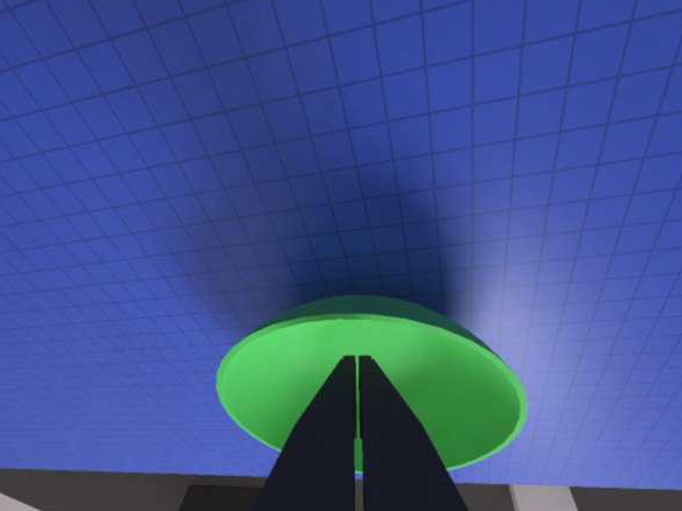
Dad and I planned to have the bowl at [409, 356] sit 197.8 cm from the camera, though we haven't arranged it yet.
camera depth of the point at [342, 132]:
12 cm.
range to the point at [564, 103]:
10.5 cm.
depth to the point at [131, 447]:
34.4 cm.
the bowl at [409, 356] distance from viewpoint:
19 cm.
